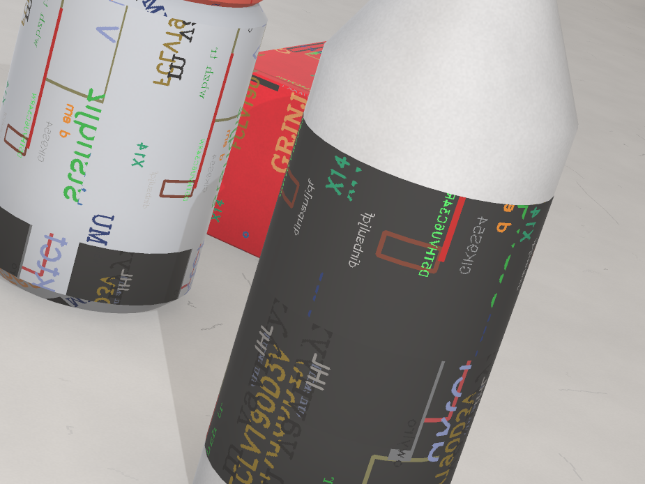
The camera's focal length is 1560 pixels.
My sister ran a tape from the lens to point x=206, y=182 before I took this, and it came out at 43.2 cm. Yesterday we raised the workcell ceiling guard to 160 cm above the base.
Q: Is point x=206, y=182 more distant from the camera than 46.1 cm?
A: no
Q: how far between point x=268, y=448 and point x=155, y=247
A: about 11.3 cm
